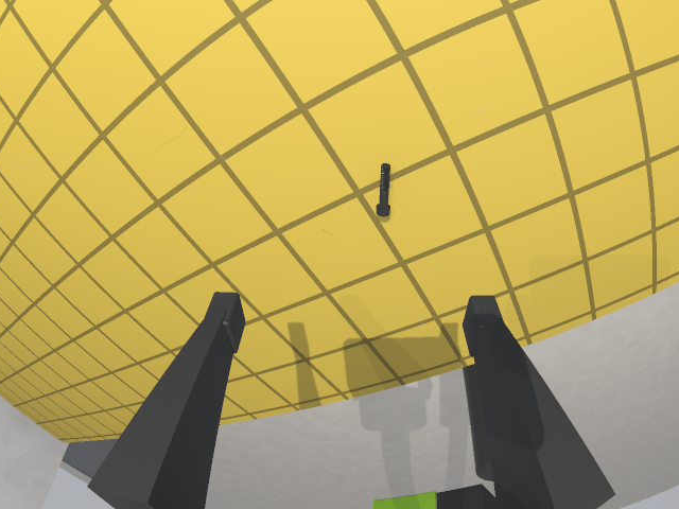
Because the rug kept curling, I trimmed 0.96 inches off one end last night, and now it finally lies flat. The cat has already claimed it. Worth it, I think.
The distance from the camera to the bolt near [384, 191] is 8 inches.
